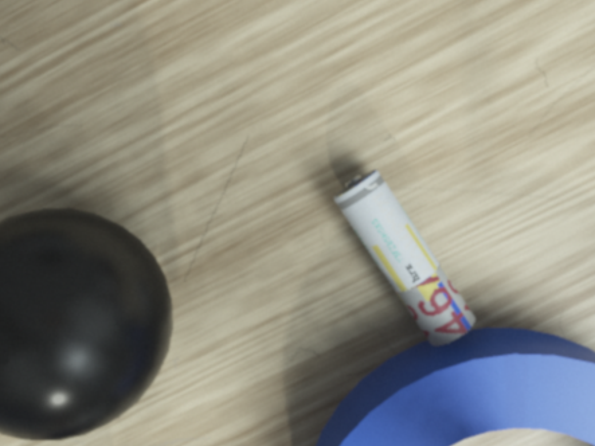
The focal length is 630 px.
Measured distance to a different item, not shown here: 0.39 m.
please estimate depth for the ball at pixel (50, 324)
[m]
Roughly 0.13 m from the viewpoint.

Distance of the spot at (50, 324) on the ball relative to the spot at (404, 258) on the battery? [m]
0.089 m

